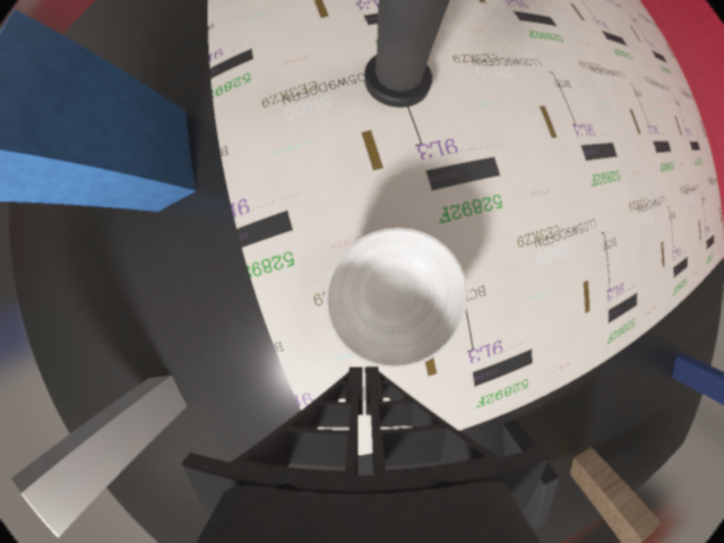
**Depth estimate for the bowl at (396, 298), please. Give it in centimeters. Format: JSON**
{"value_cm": 33}

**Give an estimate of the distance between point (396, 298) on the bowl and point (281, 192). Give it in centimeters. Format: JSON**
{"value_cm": 20}

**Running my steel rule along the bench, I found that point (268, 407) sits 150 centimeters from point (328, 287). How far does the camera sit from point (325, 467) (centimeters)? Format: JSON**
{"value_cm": 149}

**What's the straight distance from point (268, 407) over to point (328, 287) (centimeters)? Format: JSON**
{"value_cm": 150}

